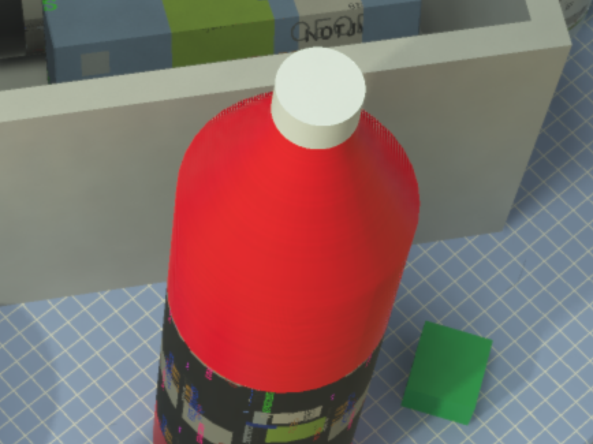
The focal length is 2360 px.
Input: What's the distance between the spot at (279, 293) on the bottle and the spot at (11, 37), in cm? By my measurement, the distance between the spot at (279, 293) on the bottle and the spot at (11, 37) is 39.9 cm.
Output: The answer is 39.9 cm.
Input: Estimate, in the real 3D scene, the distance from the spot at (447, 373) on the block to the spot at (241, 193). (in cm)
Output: Straight line: 34.7 cm.
